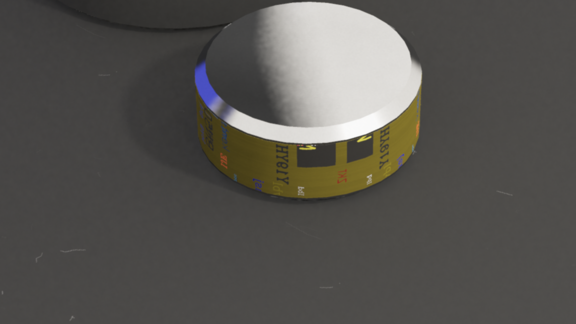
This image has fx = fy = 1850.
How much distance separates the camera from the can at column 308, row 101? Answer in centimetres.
67.4 centimetres.

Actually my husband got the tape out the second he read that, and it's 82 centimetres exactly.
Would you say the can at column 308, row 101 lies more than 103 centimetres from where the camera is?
No.

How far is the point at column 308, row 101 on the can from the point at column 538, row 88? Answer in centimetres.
13.4 centimetres.

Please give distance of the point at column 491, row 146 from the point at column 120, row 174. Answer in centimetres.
17.2 centimetres.

